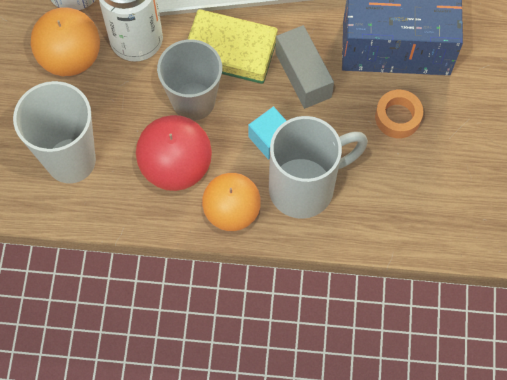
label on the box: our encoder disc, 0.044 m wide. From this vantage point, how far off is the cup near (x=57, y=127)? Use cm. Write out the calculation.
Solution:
Physical span ≈ 7.2 cm
Edges: (33, 153), (89, 106)
Apparent span = √((89 - 33)² + (153 - 106)²) = 73 px
Focal length ≈ 1030 px
Depth = focal length × physical span / apparent span = 1030 × 7.2 / 73 = 101.6 cm
